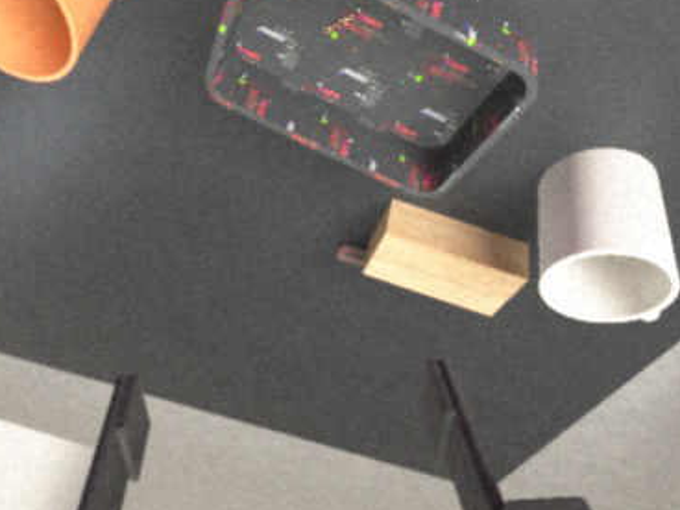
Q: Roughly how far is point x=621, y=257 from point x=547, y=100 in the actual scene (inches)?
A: 4.8
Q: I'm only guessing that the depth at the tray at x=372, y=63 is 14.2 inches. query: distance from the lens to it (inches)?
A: 13.8
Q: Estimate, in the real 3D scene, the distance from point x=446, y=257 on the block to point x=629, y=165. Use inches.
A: 5.3
